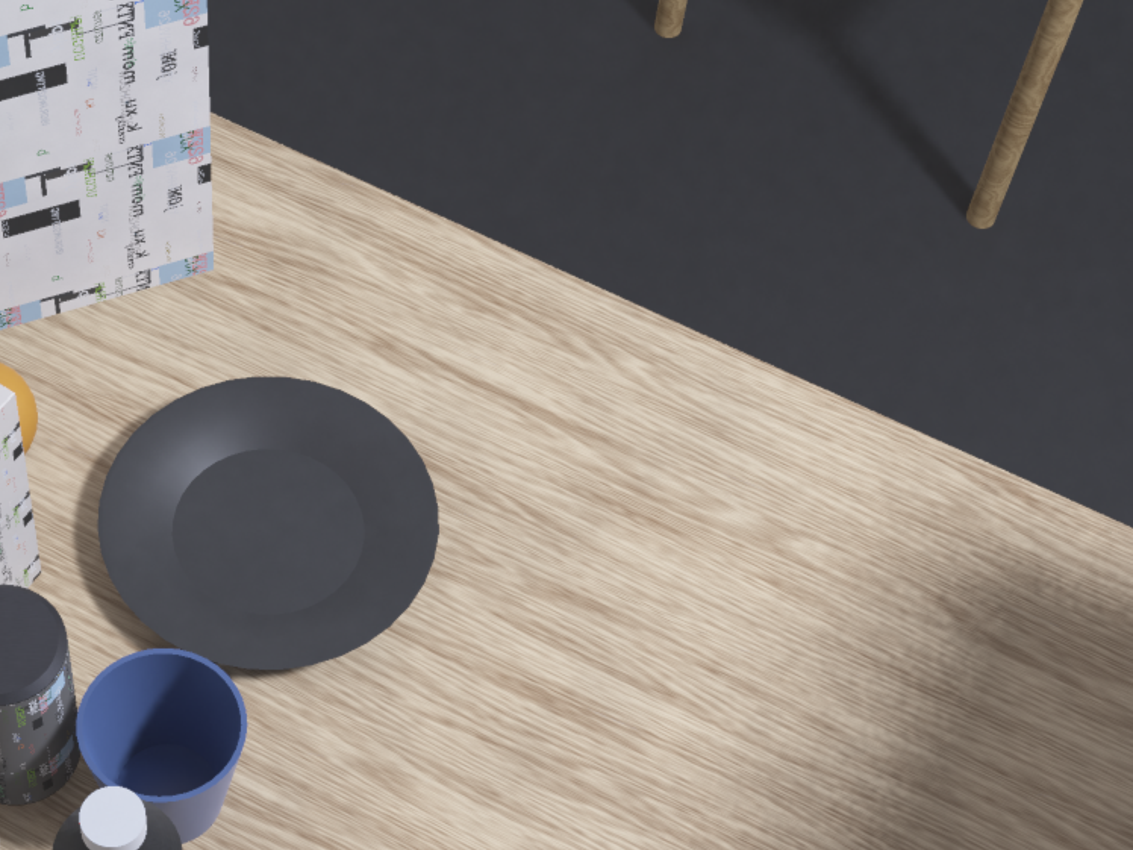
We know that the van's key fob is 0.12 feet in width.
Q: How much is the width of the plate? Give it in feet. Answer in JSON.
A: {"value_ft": 0.6}
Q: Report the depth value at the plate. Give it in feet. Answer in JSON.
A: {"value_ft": 4.6}
